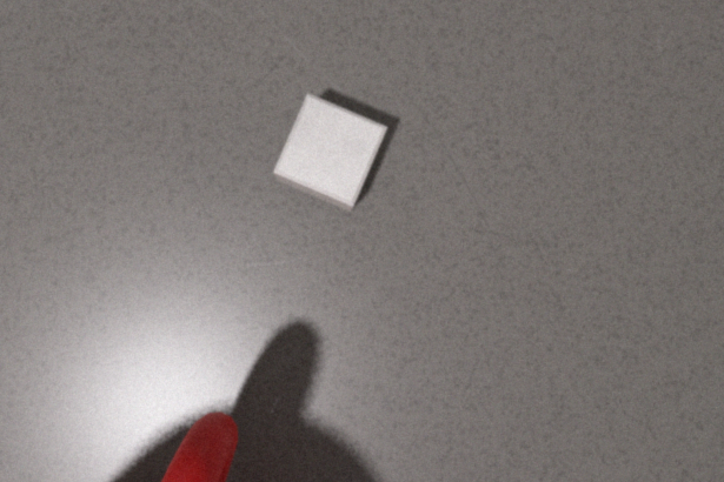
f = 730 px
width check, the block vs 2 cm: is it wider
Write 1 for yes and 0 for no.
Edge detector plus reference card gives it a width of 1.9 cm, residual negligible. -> 0
